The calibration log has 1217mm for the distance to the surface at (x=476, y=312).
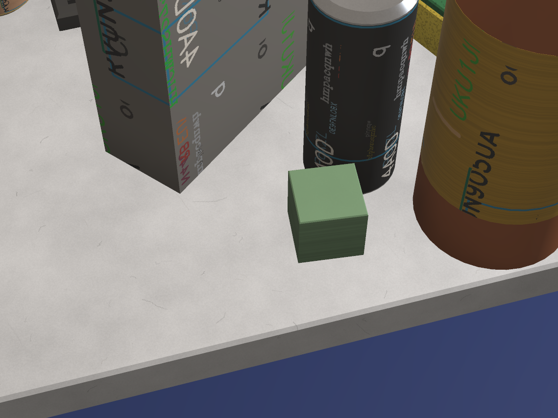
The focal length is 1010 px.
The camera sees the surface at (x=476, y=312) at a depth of 1217mm.
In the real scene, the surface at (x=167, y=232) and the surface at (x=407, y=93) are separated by 170mm, point to point.
